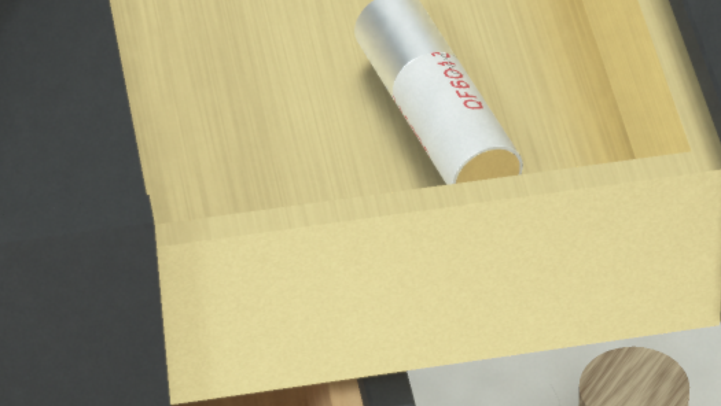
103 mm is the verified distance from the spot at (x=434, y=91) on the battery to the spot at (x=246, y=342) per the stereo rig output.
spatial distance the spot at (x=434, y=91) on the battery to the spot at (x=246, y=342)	103 mm
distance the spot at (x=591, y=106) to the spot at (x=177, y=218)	122 mm
